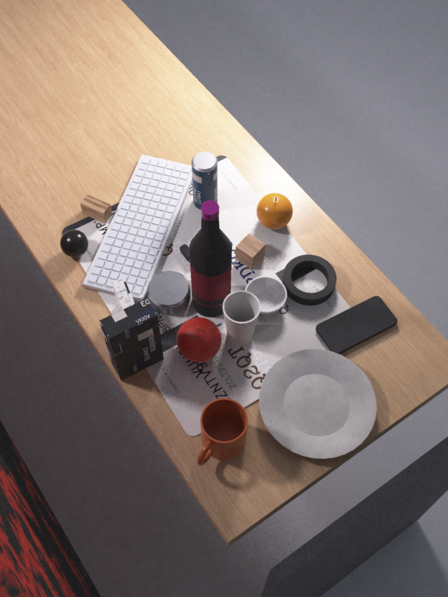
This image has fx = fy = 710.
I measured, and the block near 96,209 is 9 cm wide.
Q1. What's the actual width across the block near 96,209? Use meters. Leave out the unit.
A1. 0.09

